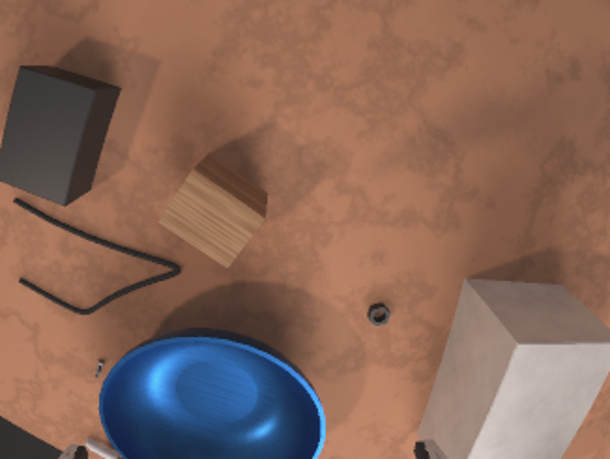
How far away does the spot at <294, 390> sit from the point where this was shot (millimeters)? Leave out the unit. 272
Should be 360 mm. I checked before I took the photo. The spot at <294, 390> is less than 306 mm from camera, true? No.
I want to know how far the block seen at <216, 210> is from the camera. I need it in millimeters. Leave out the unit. 258
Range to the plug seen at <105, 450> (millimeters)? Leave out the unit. 392
